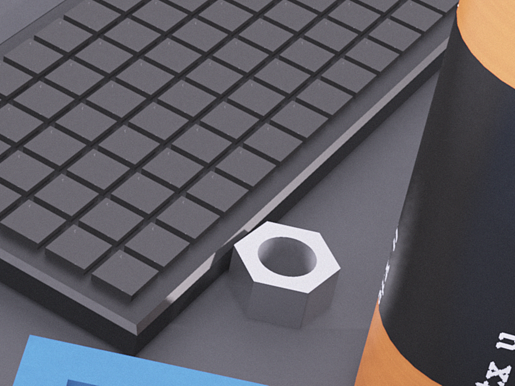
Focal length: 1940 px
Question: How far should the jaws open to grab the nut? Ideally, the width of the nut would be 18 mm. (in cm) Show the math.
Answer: Depth: about 66.1 cm
Edge pixels: (230, 263), (335, 287)
Size in the image = sqrt((335 - 230)^2 + (287 - 263)^2) = 108 px
Real size = depth * size in the image / focal length = 66.1 * 108 / 1940 = 3.7 cm
